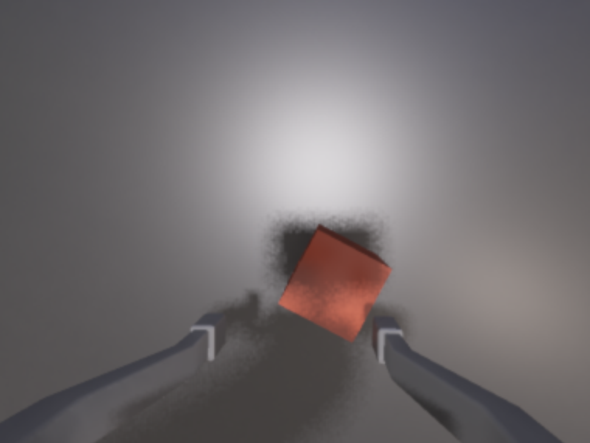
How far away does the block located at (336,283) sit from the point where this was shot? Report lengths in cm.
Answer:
Close to 17.7 centimetres.
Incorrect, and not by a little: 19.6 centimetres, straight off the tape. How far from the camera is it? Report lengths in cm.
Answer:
It's 19.6 centimetres away.
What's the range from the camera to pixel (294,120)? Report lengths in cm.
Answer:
24.7 centimetres from the camera.
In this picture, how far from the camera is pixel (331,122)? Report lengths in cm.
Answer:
24.4 centimetres.
